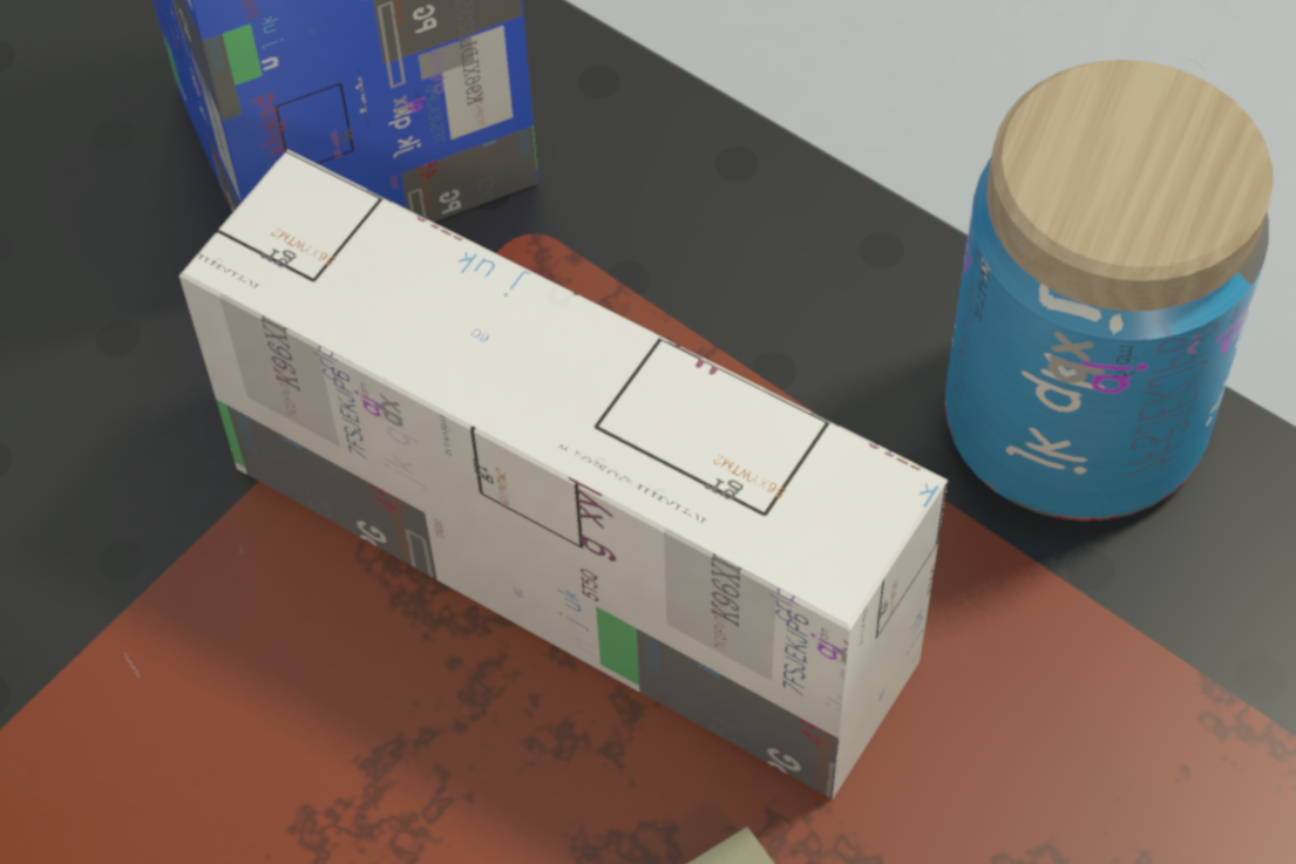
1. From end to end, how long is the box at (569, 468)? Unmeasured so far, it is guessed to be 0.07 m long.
0.18 m
